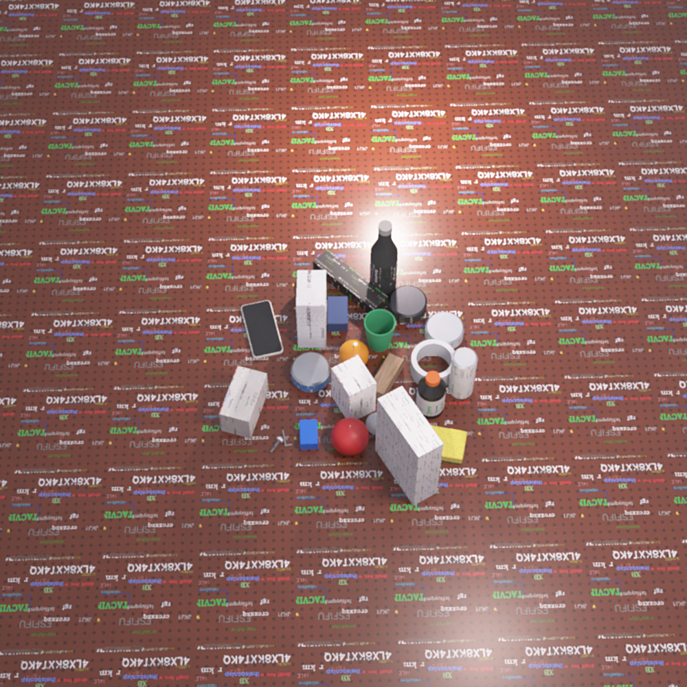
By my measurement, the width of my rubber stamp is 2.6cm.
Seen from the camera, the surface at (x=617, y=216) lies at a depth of 323cm.
